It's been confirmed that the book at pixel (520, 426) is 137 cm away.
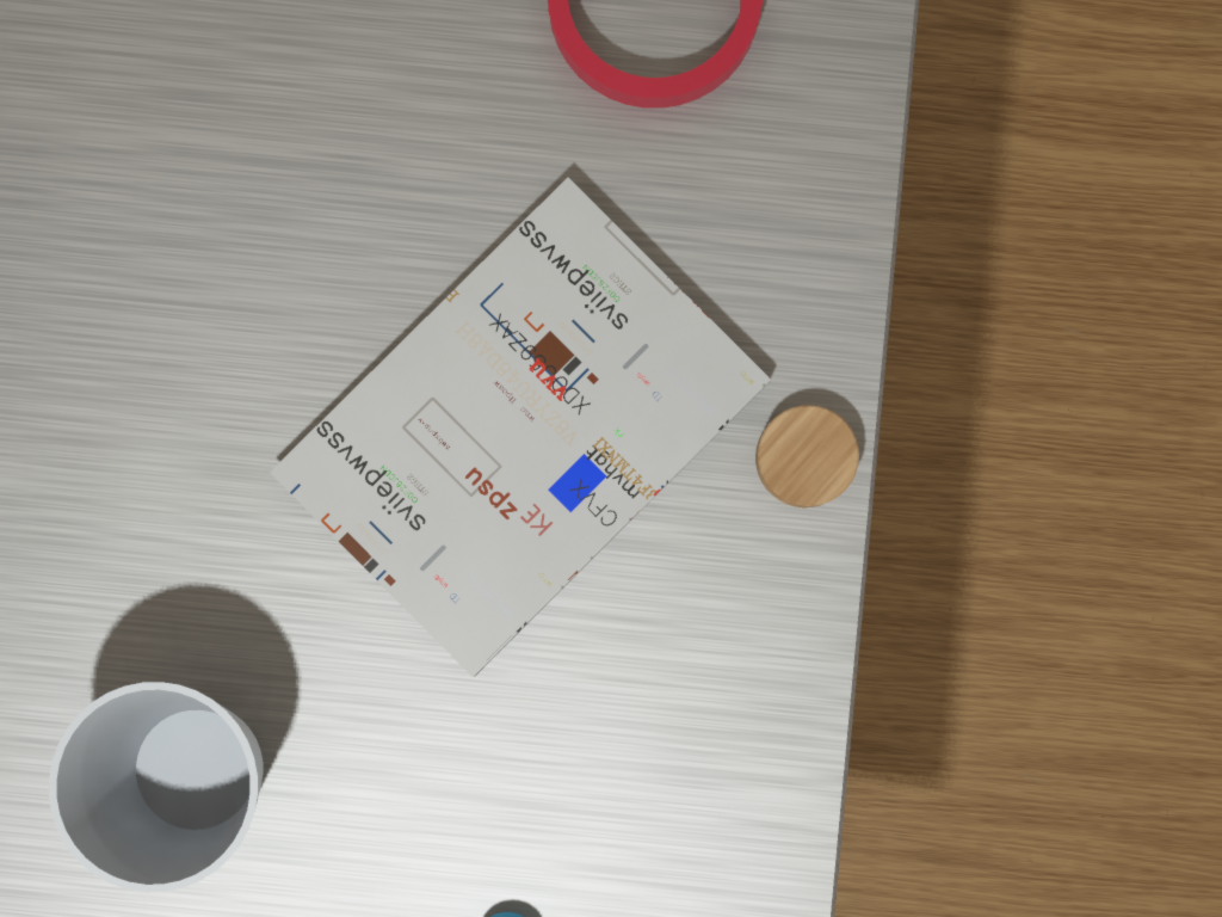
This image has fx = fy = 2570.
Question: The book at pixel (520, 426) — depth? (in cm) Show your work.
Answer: Distance from the camera ≈ 137.0 cm (as stated)
So the depth is 137.0 cm.
